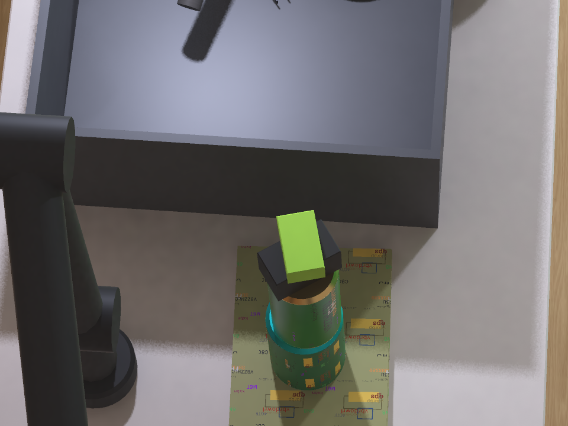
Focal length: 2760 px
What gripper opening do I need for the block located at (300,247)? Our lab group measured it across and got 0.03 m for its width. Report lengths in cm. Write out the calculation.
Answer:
True size = 3.0 cm (from the question)
Answer: 3.0 cm
